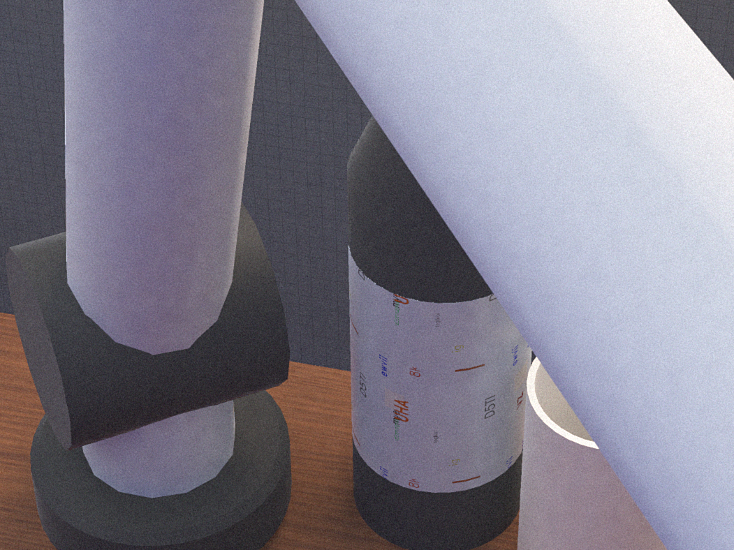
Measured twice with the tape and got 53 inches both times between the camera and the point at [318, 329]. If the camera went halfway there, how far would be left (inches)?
26.5
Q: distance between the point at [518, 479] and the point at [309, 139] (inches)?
13.5
